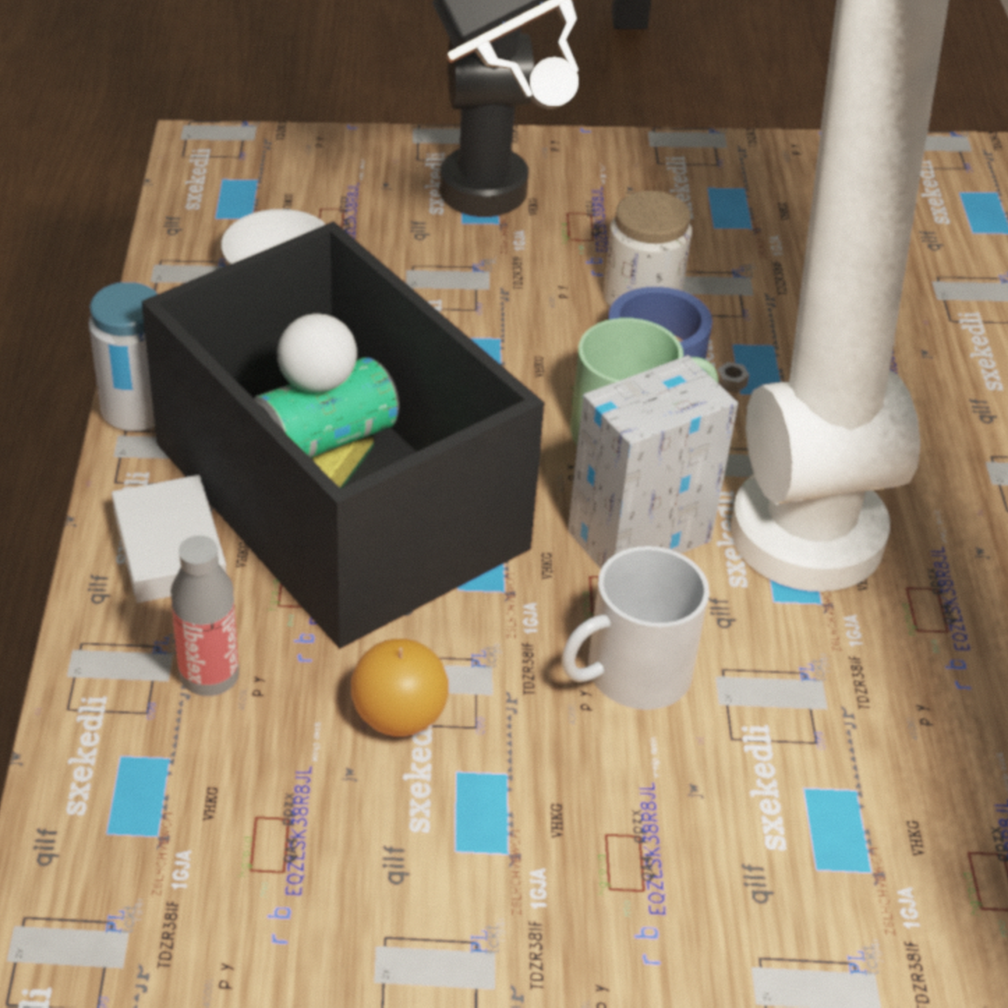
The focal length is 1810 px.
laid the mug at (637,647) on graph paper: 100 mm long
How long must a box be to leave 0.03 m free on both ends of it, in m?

0.16 m

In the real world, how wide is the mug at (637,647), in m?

0.07 m

